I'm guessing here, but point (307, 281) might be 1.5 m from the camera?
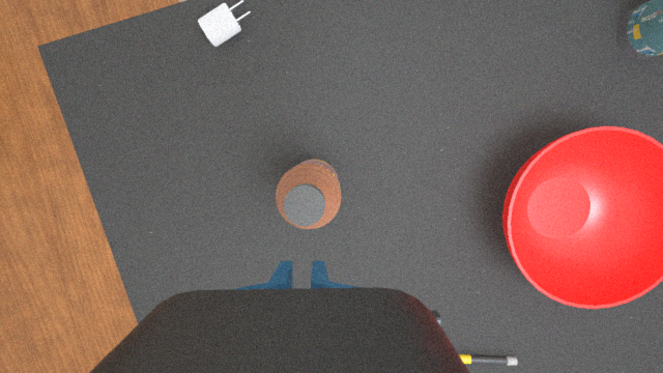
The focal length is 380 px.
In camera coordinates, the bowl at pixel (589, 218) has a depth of 0.419 m.
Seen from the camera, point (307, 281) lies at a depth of 0.433 m.
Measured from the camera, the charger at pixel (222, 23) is 0.379 m away.
